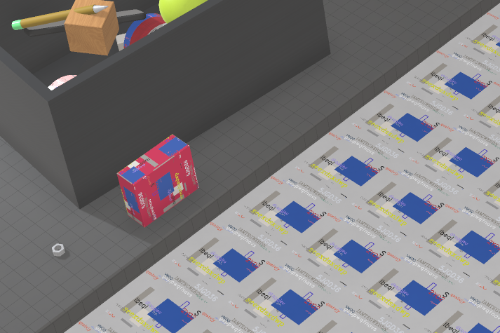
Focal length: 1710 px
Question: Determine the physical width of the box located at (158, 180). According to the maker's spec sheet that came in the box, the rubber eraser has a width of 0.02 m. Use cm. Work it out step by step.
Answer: Depth ≈ 196.0 cm
Endpoints: (124, 204), (192, 157)
Span in pixels = √((192 − 124)² + (204 − 157)²) = 83 px
True span = depth × span in pixels ÷ focal length = 196.0 × 83 ÷ 1710 = 9.5 cm
